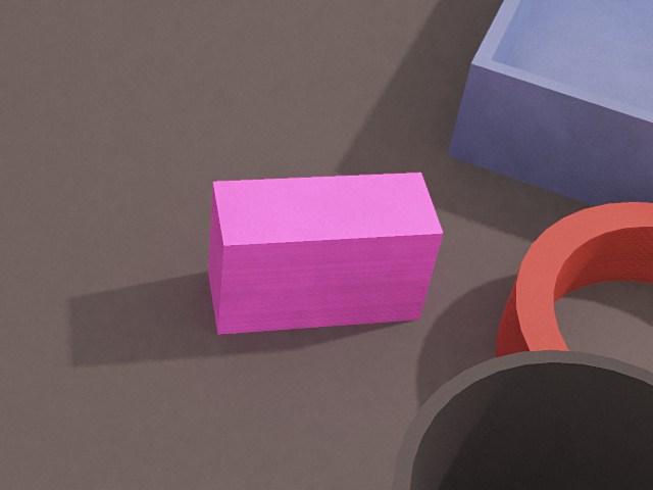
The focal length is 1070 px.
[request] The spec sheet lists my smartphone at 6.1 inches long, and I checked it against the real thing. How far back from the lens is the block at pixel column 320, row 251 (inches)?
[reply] 11.2
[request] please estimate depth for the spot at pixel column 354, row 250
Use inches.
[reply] 11.3
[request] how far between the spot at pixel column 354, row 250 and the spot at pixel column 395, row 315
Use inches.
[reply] 1.3
